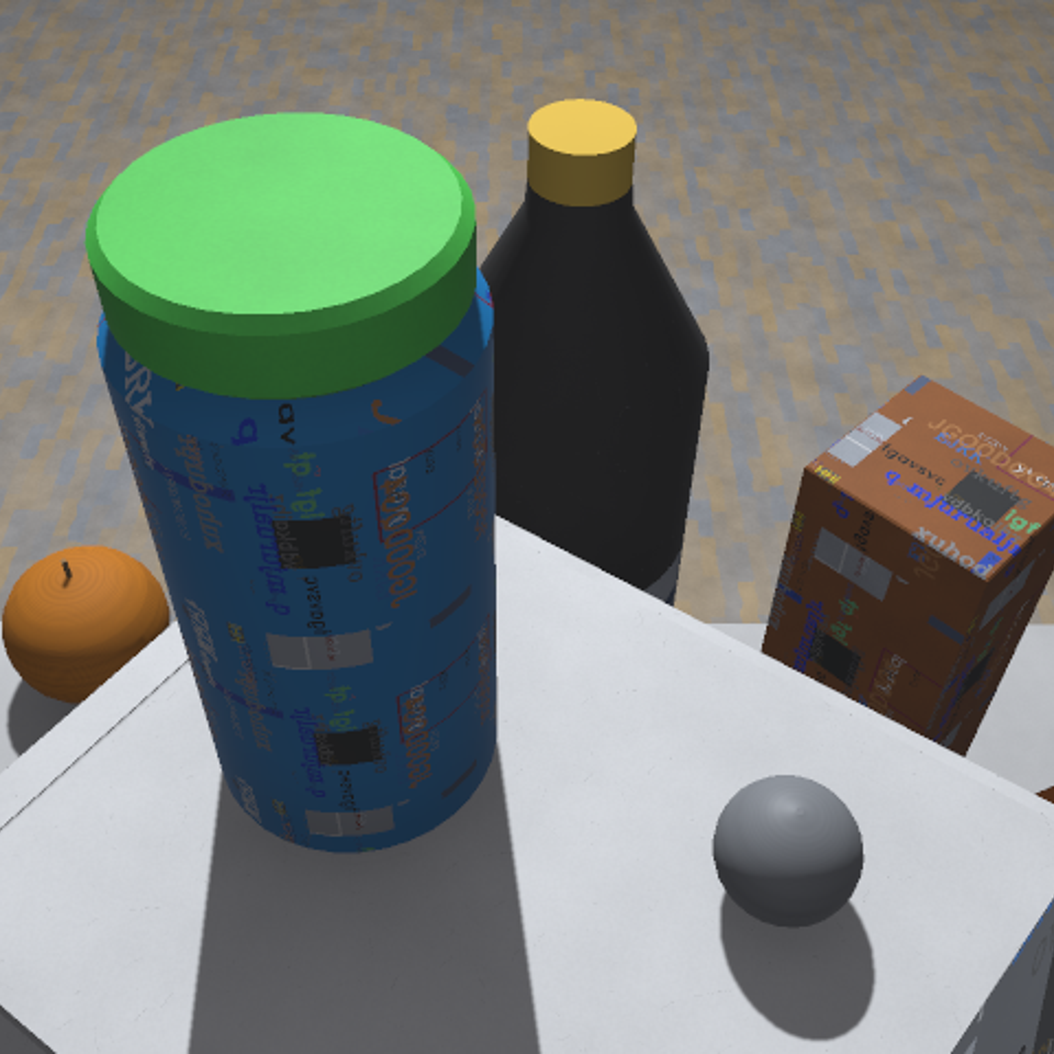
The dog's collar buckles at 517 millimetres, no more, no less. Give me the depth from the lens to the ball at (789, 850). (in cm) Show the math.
Actual size ≈ 2.8 cm
Edge pixels: (714, 851), (861, 851)
Size in the image = 861 - 714 = 147 px
Focal length ≈ 1270 px
Distance = focal length · actual size / size in the image = 1270 · 2.8 / 147 = 24.2 cm
